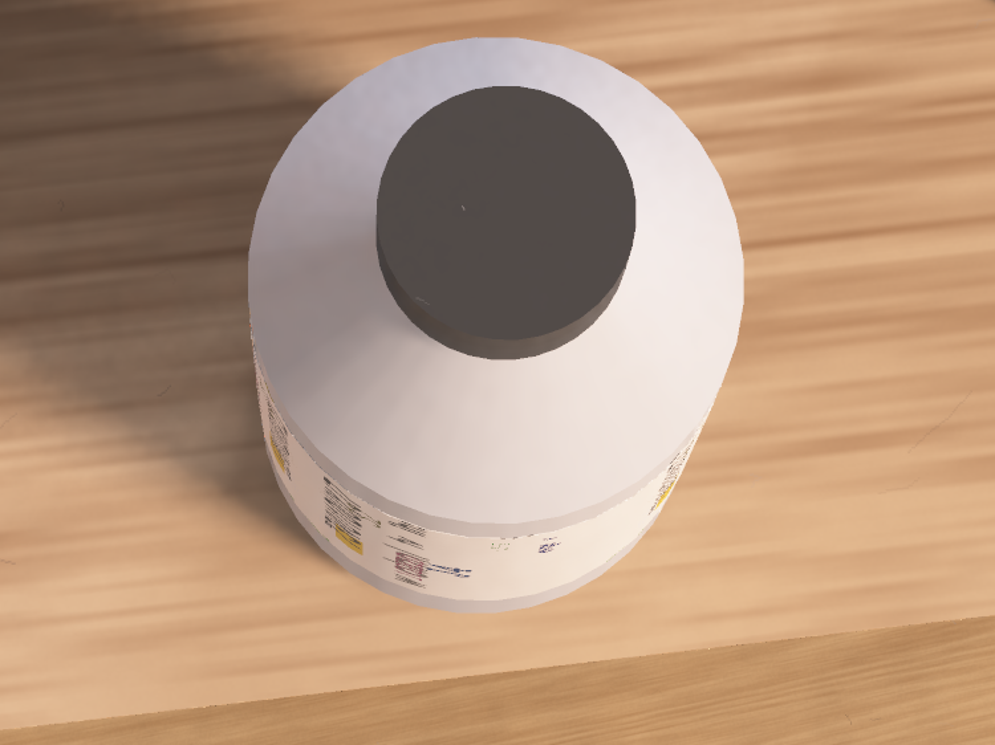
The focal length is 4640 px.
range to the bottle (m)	0.531
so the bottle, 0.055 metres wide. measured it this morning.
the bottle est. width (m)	0.055
